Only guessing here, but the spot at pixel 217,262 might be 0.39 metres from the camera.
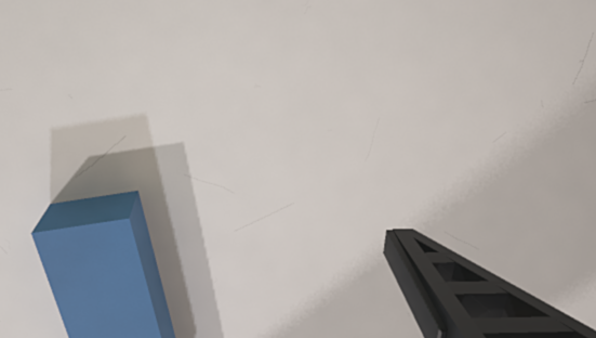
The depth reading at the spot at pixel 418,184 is 0.214 metres.
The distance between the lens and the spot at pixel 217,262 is 0.216 metres.
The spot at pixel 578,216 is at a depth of 0.233 metres.
